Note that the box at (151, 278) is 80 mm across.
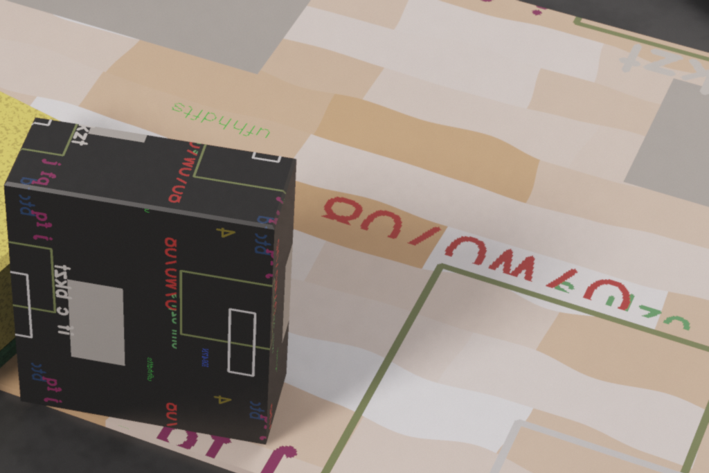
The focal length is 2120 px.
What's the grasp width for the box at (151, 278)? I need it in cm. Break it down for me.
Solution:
Physical size ≈ 8.0 cm, as given
There's nothing to calculate: the width is 8.0 cm.
